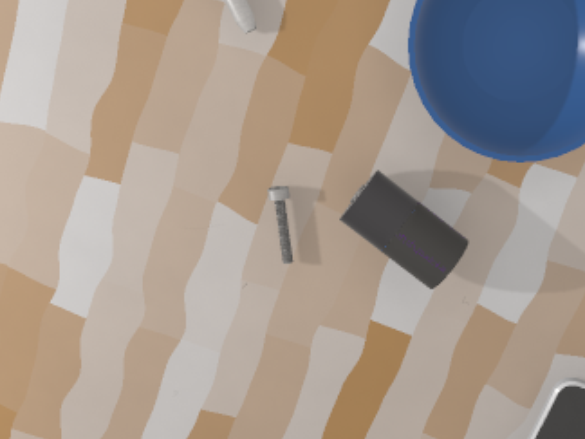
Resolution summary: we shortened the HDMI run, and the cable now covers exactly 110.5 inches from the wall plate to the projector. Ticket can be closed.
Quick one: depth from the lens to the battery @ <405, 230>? 15.1 inches
